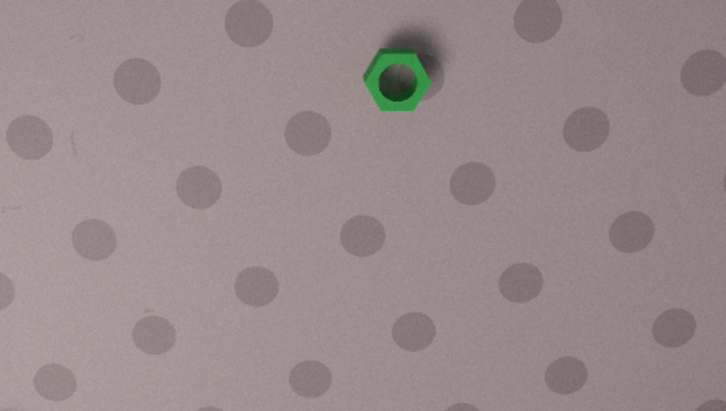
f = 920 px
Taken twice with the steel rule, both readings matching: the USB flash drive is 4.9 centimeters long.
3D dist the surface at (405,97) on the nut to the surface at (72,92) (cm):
9.5
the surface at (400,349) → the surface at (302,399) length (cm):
3.6
